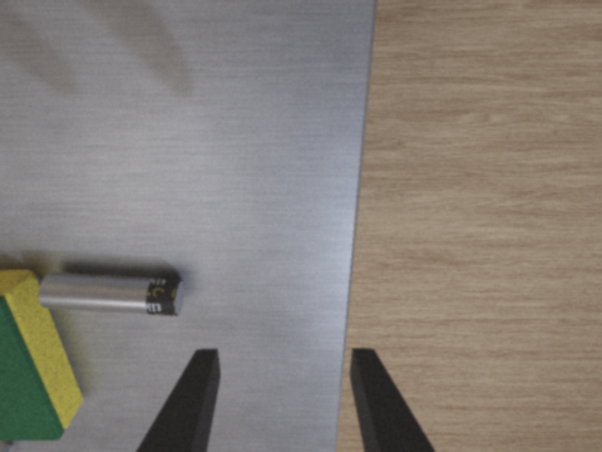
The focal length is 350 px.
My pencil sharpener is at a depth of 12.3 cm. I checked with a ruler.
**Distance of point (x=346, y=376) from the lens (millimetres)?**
1293 mm

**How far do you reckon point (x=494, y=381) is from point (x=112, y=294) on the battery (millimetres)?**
1514 mm

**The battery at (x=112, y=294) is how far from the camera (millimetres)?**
163 mm

